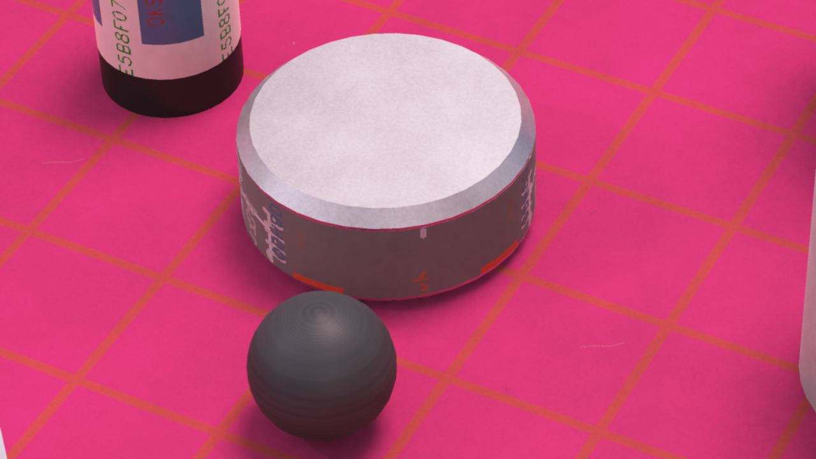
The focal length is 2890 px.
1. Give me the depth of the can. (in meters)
0.8
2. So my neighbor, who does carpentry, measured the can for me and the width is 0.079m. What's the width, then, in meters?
0.079
